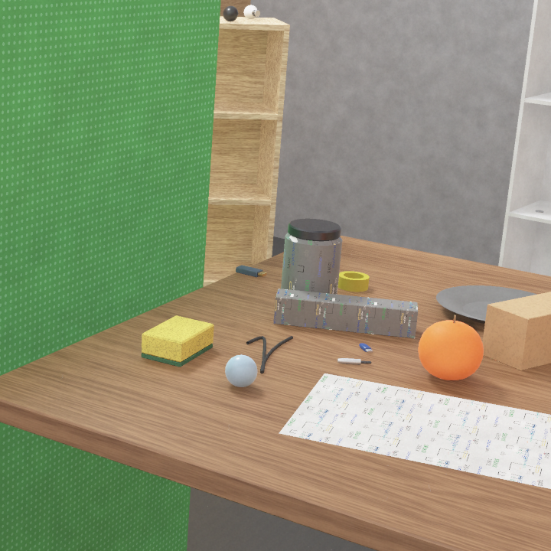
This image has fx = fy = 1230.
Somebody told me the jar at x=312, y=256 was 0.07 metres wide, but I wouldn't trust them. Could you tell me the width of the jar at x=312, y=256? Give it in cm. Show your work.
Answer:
Depth ≈ 177.6 cm
Endpoints: (284, 252), (339, 257)
Apparent size = √((339 - 284)² + (257 - 252)²) = 55 px
Real size = depth · apparent size / focal length = 177.6 · 55 / 1230 = 7.9 cm
